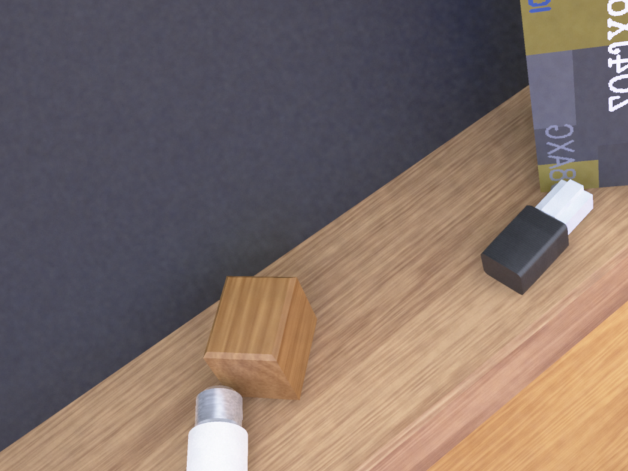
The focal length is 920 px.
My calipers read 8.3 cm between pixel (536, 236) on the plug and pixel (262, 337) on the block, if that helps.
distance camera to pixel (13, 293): 24.4 cm
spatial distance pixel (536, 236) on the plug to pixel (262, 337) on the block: 8.3 cm
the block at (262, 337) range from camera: 24.7 cm
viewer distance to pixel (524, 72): 30.6 cm
